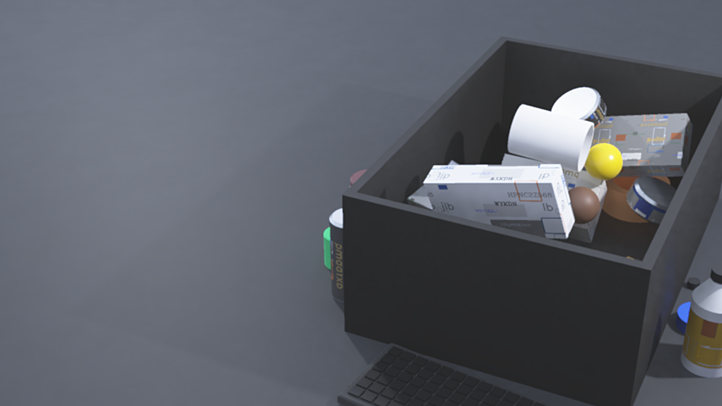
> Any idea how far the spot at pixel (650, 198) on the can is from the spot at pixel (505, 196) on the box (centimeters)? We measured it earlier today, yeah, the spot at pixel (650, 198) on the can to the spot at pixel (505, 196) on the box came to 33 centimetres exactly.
33 centimetres
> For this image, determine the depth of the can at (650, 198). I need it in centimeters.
150 centimetres
